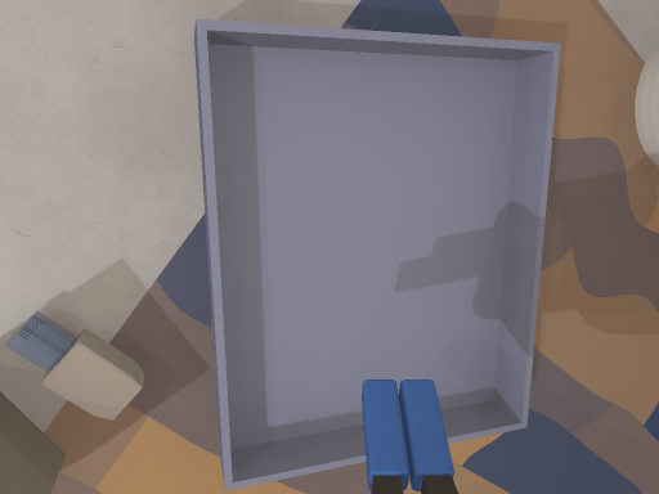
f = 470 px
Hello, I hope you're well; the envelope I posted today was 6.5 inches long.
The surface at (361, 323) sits 7.3 inches from the camera.
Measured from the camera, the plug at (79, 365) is 5.8 inches away.
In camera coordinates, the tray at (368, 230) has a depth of 7.1 inches.
